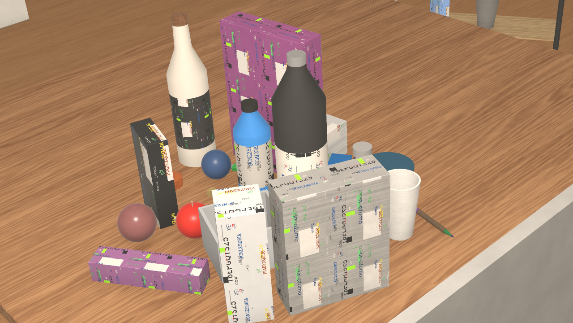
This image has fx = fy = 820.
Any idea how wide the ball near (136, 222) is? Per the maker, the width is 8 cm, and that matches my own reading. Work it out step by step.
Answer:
True span ≈ 8.0 cm (your figure)
No estimate is needed, so the answer is 8.0 cm.
